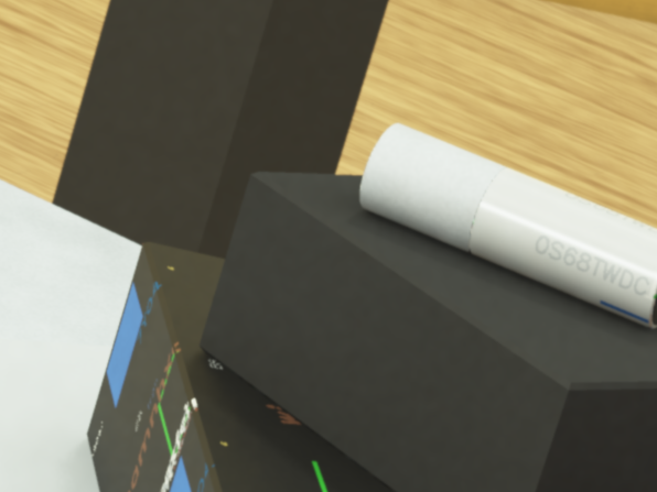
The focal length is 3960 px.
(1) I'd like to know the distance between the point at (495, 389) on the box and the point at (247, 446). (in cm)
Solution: 4.2 centimetres
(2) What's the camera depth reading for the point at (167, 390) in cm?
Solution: 62.2 centimetres
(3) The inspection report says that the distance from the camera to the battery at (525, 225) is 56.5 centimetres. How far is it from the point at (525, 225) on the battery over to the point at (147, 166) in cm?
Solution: 134 centimetres
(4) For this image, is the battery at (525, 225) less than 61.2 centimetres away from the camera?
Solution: yes
